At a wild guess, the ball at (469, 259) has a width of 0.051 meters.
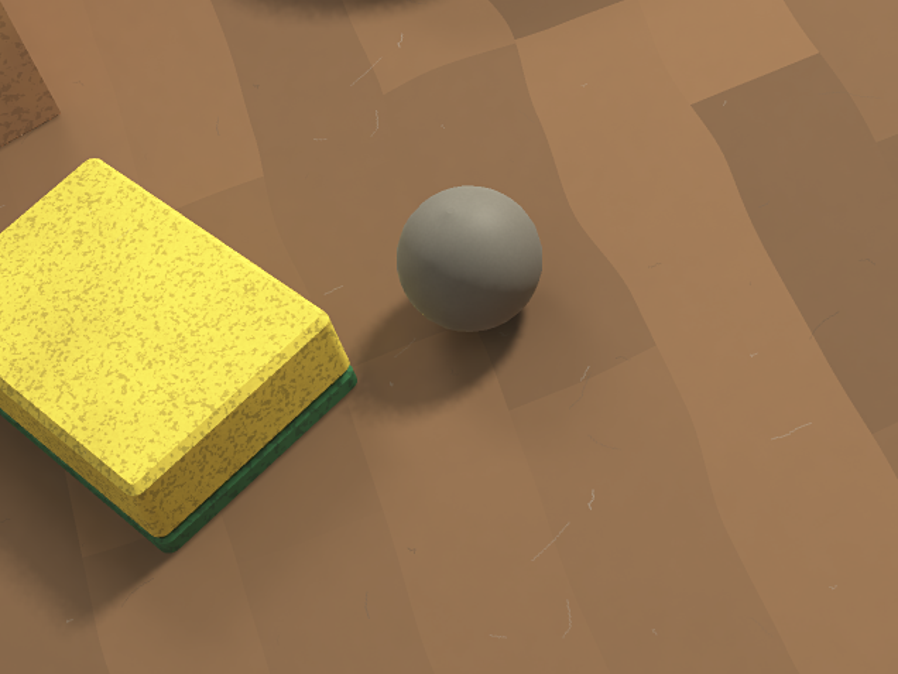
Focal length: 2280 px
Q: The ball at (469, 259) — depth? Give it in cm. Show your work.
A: True size ~ 3.5 cm
Edges: (397, 259), (541, 259)
Size in pixels = 541 - 397 = 144 px
Distance = focal length * true size / size in pixels = 2280 * 3.5 / 144 = 55.4 cm
